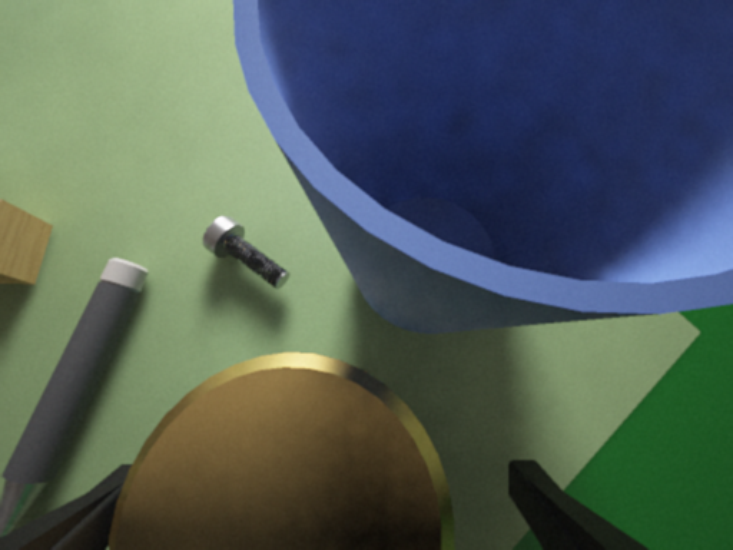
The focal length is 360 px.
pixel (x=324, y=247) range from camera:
144 millimetres
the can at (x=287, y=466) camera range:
89 millimetres
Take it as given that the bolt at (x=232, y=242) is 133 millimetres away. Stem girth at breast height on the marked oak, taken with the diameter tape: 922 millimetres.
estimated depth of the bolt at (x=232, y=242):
133 millimetres
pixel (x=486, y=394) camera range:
129 millimetres
